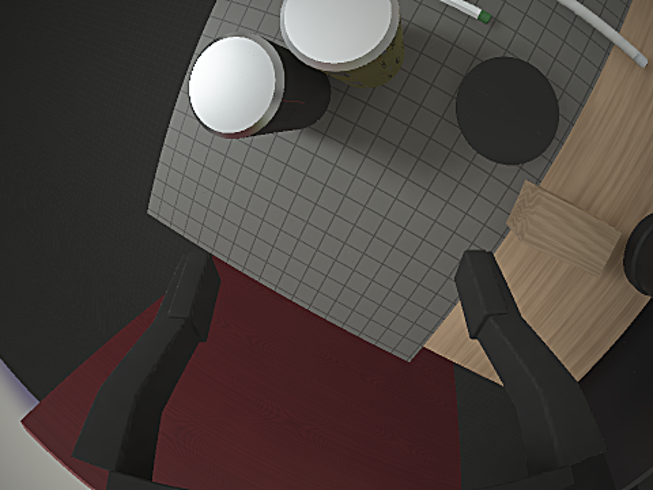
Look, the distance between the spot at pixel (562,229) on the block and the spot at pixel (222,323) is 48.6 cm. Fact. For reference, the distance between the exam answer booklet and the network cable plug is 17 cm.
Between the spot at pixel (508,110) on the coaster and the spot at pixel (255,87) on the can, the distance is 20.7 cm.
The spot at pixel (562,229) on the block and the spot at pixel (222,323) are 48.6 cm apart.
